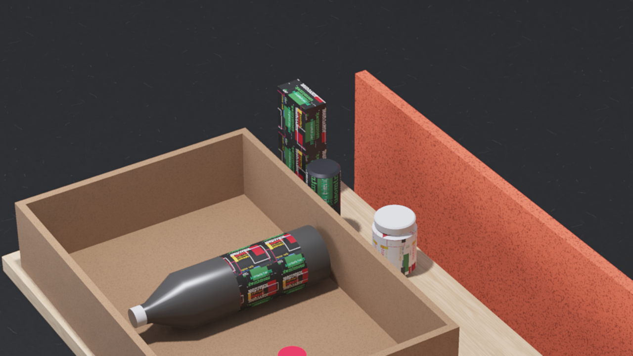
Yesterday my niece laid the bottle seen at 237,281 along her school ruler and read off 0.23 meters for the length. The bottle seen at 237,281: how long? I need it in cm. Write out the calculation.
True size = 23.0 cm (given)
Answer: 23.0 cm
